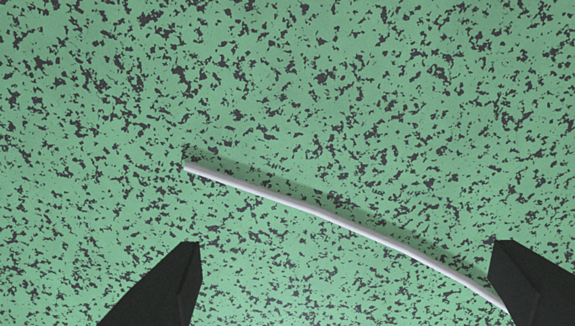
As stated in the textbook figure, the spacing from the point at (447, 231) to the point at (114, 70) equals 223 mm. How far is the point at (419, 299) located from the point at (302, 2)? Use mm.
~212 mm
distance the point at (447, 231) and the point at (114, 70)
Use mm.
223 mm
